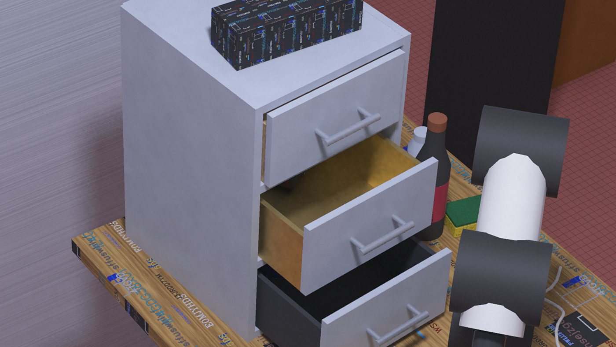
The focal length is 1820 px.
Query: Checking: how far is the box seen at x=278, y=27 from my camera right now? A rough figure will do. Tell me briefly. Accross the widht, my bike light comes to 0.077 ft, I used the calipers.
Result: That's 8 ft.
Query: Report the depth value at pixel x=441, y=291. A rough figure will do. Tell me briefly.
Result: Close to 9 ft.
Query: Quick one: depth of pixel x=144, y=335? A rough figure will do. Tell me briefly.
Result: Around 12 ft.
